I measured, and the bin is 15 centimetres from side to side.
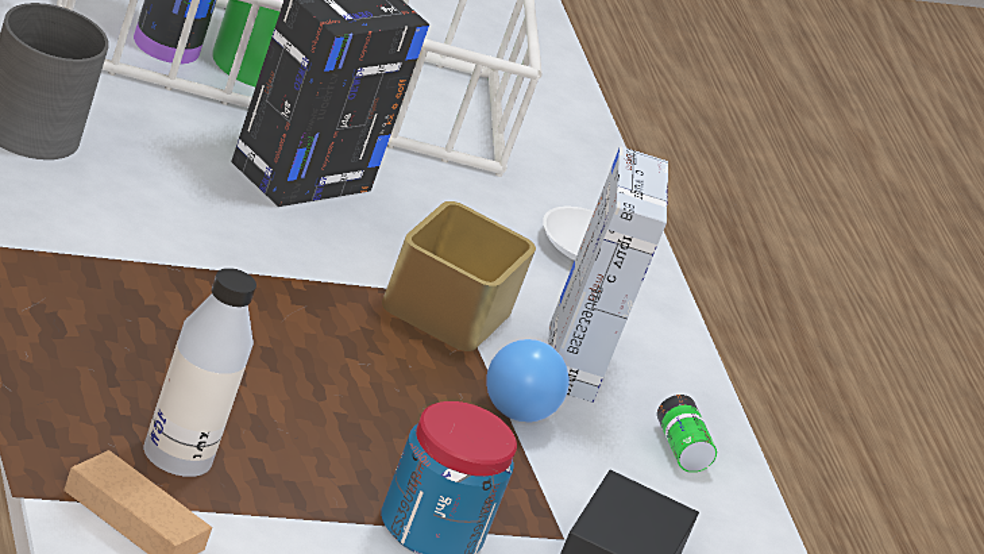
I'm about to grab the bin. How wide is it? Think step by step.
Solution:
Real size = 15.0 cm (from the question)
Answer: 15.0 cm
